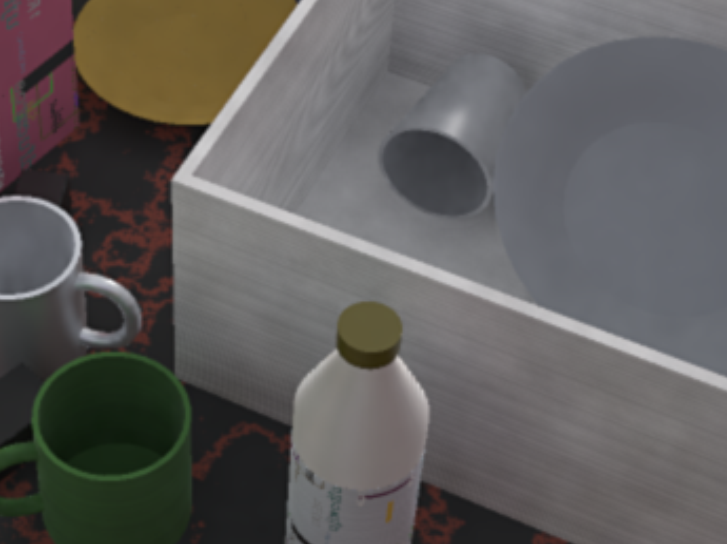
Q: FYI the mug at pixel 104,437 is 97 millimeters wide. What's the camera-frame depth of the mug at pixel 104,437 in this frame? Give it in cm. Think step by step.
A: True size ≈ 9.7 cm (from the question)
Edges: (31, 415), (191, 501)
Apparent size = √((191 - 31)² + (501 - 415)²) = 182 px
Focal length ≈ 1910 px
Distance = focal length · true size / apparent size = 1910 · 9.7 / 182 = 101.8 cm
